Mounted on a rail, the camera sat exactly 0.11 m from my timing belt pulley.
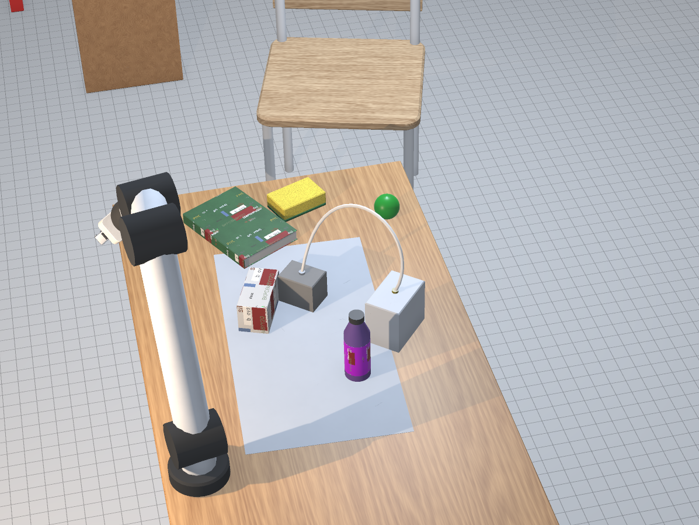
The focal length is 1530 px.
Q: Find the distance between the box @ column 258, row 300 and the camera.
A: 3.08 m
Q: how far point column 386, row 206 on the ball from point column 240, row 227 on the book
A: 0.32 m
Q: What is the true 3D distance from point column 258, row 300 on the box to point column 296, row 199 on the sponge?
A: 0.38 m
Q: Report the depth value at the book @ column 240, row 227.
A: 3.33 m
